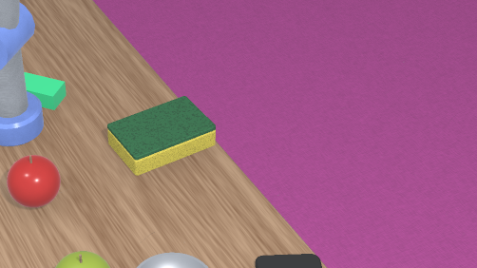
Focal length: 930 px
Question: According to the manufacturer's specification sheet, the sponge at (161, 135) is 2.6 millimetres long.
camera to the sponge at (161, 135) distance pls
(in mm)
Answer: about 1111 millimetres

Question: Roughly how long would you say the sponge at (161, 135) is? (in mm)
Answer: It looks closer to 118 millimetres, so I'd double-check that 2.6 millimetres.

